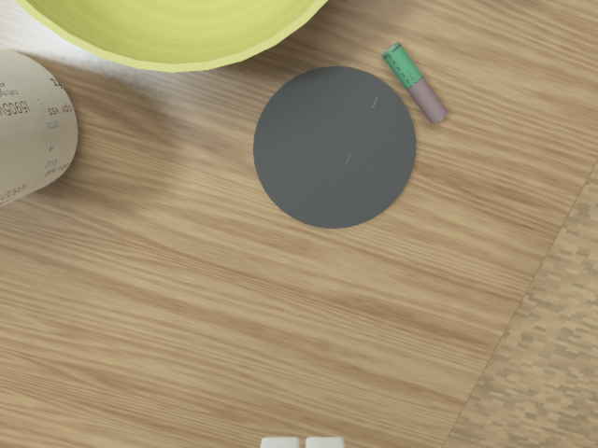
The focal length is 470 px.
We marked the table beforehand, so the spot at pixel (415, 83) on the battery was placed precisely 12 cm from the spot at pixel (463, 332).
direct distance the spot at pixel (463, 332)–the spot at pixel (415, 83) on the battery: 12 cm
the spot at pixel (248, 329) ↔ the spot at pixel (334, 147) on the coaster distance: 9.7 cm
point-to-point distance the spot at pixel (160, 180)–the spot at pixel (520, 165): 15.5 cm
